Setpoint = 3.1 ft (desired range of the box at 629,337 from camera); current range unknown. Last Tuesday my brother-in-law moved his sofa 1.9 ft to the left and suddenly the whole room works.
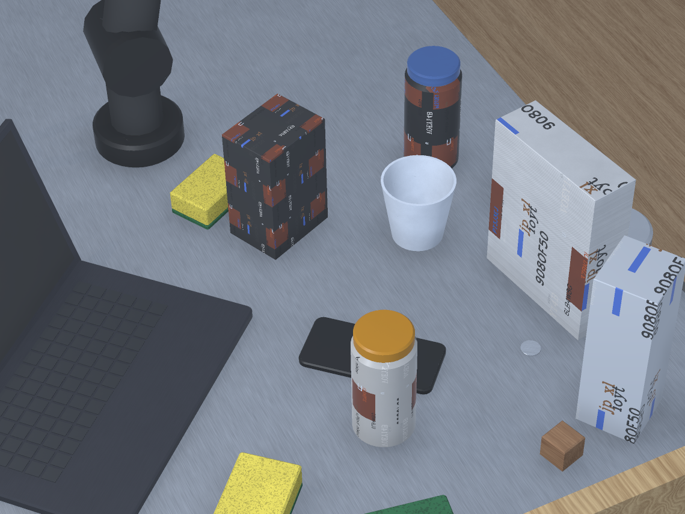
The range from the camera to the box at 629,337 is 5.3 ft.
